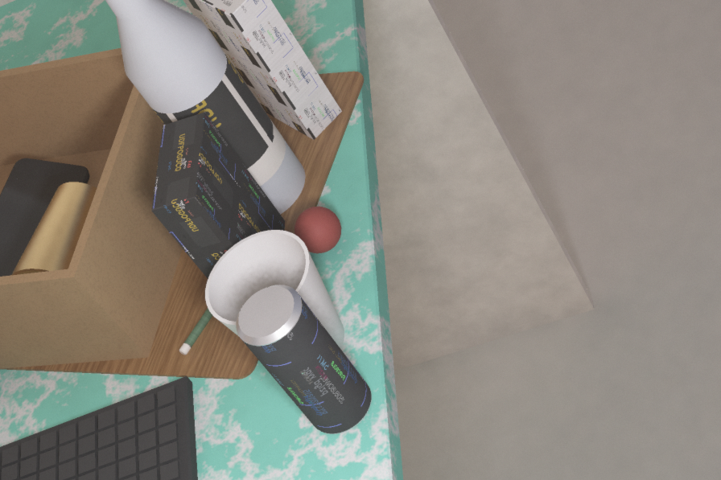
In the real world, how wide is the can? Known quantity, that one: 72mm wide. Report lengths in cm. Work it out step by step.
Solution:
Real size ≈ 7.2 cm (your figure)
So the width is 7.2 cm.
